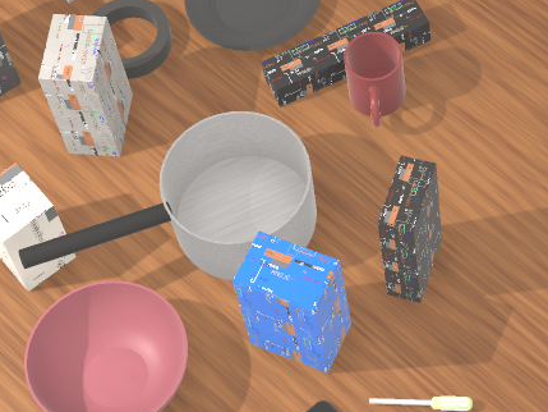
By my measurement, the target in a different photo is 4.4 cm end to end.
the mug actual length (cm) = 12
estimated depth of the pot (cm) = 218
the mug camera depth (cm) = 224
